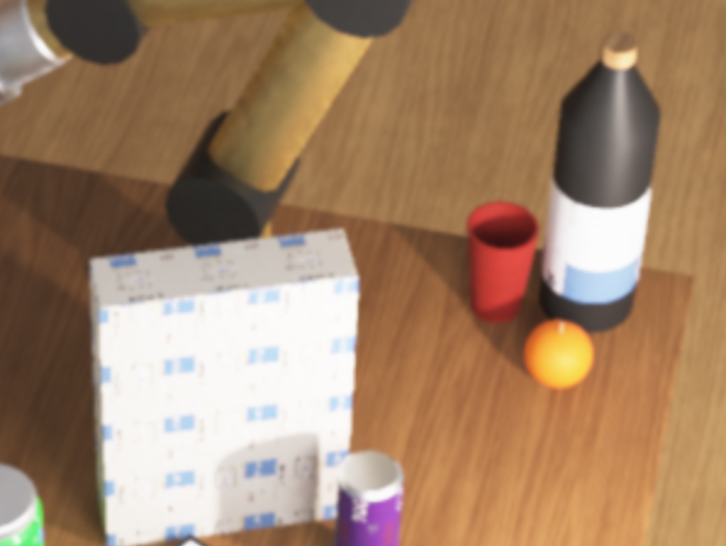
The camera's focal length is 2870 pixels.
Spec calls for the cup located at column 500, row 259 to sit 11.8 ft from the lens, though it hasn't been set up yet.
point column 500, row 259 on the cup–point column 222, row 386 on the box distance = 1.2 ft
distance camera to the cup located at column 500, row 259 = 8.5 ft
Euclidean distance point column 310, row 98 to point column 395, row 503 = 1.1 ft
